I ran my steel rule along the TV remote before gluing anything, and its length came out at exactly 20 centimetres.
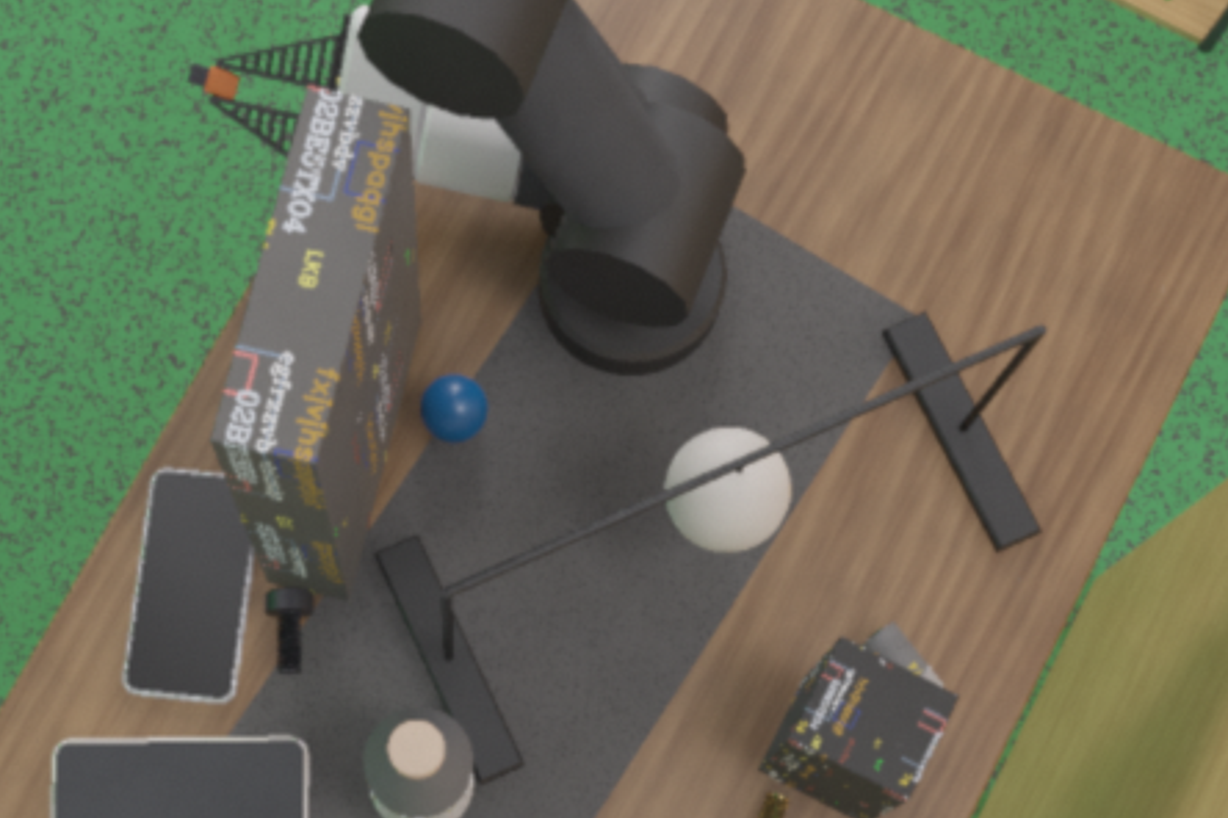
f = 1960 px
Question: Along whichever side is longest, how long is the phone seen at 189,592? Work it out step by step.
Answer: Depth ≈ 122.6 cm
Endpoints: (177, 697), (207, 473)
Apparent size = √((207 - 177)² + (697 - 473)²) = 226 px
Real size = depth × apparent size / focal length = 122.6 × 226 / 1960 = 14.1 cm
